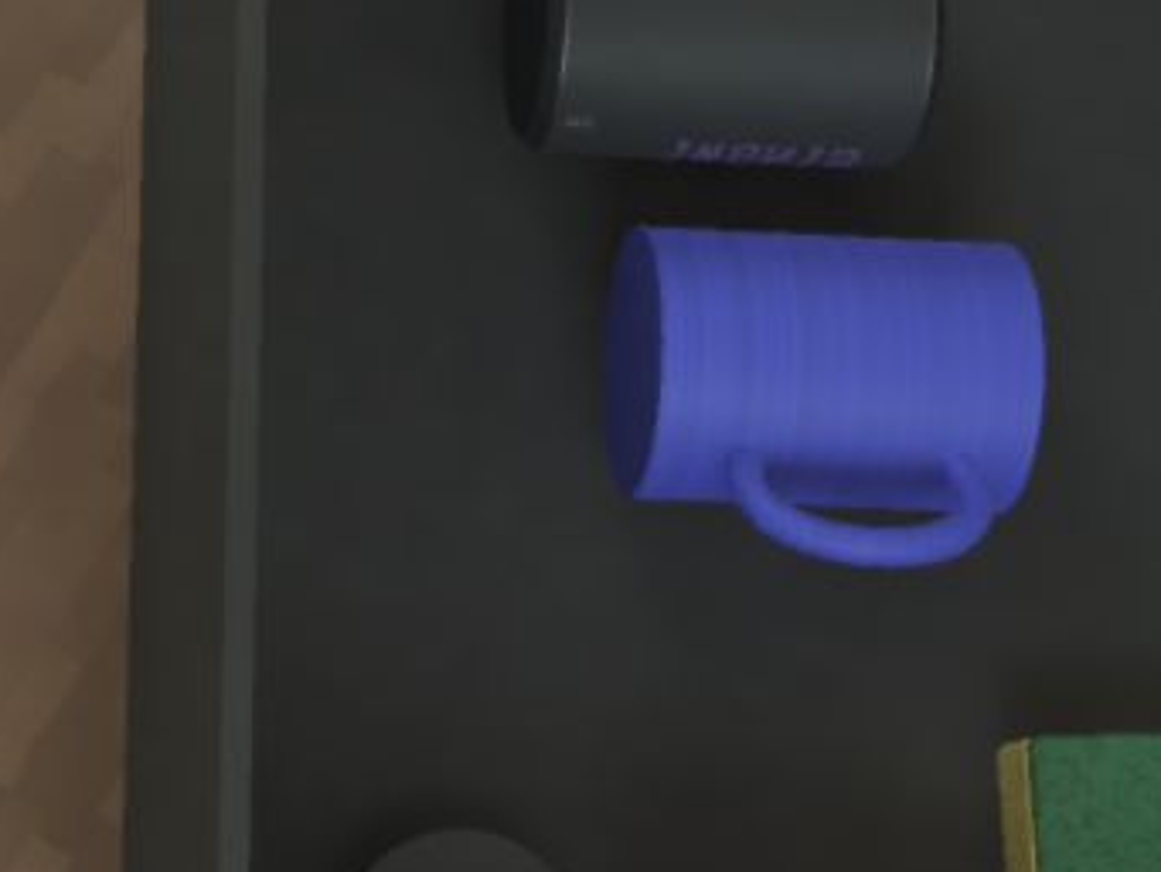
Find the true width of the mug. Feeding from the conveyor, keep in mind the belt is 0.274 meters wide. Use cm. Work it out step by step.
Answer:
Distance from the camera: about 106.7 cm
Opposite edges: (605, 388), (1040, 409)
Size in pixels = sqrt((1040 - 605)^2 + (409 - 388)^2) = 436 px
Focal length: about 3920 px
Actual size = distance from the camera * size in pixels / focal length = 106.7 * 436 / 3920 = 11.9 cm
